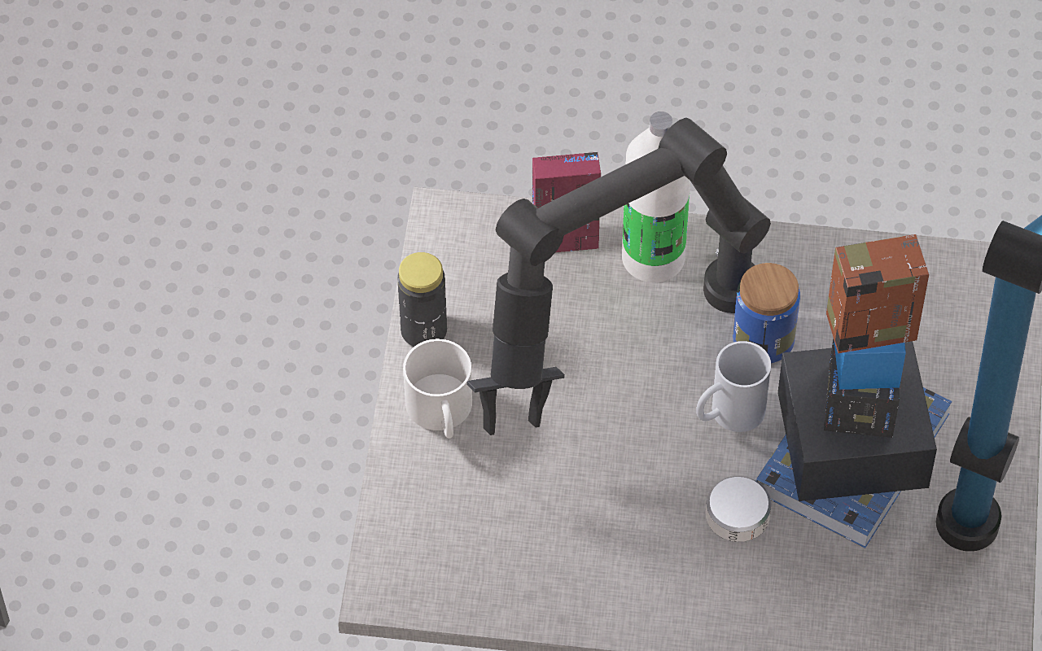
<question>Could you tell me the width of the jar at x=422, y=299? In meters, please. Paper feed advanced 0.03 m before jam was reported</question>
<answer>About 0.06 m</answer>
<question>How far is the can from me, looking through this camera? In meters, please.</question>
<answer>About 4.08 m</answer>
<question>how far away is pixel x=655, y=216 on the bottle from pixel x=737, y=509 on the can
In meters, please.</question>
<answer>About 0.41 m</answer>
